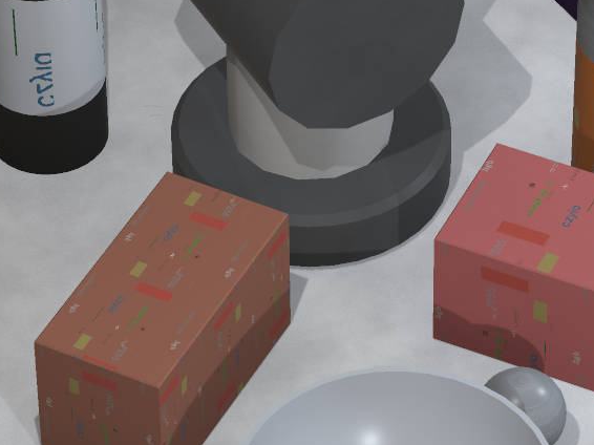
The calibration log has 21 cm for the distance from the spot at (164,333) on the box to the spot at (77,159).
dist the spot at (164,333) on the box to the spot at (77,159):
21 cm
